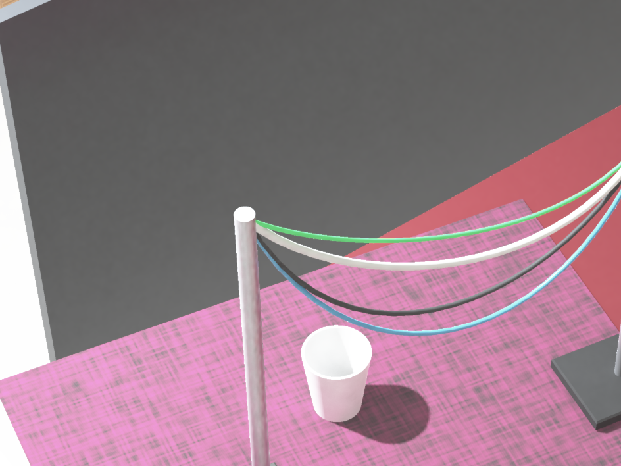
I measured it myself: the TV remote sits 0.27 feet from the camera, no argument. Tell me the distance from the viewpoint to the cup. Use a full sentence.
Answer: The cup has a depth from the camera of 7 feet.
